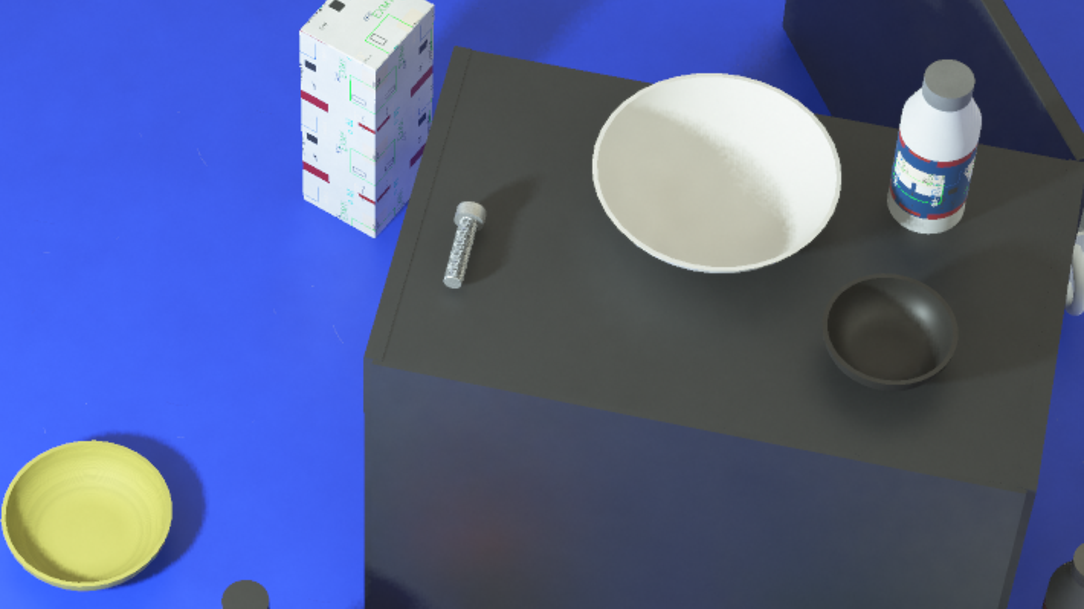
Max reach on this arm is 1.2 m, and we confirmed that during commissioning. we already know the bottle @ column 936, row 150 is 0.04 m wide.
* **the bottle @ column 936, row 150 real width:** 0.04 m
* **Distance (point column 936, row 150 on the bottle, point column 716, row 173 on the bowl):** 0.13 m
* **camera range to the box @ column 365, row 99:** 2.25 m
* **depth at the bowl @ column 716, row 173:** 2.03 m
